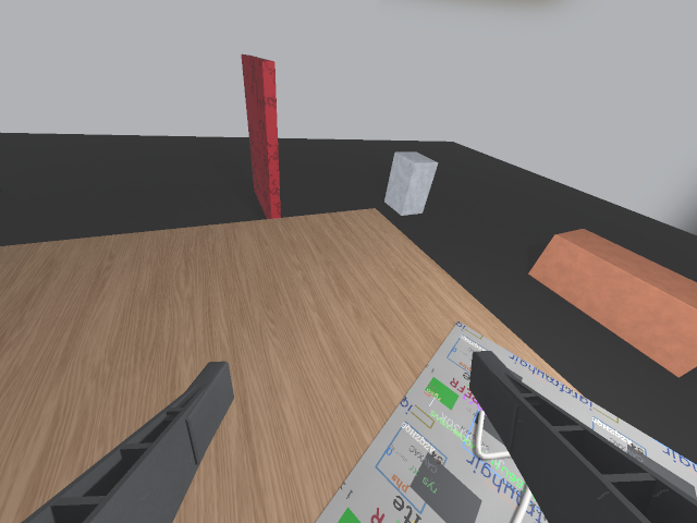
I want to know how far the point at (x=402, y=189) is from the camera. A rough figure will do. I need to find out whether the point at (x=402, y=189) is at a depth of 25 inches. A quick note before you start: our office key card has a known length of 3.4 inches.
Approximately 93 inches.
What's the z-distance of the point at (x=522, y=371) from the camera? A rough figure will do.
Looks like 17 inches.
